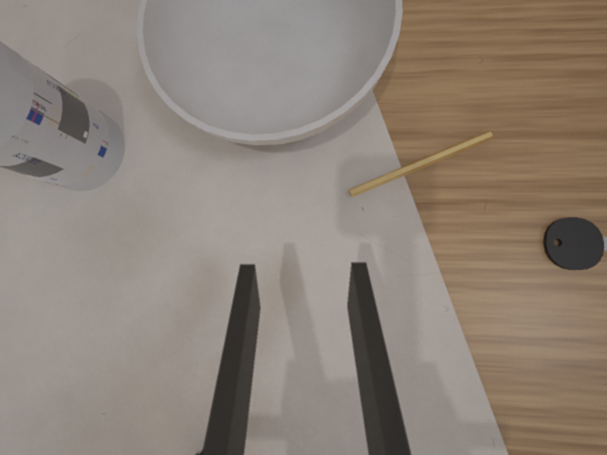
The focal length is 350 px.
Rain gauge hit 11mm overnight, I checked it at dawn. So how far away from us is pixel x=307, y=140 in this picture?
about 198mm
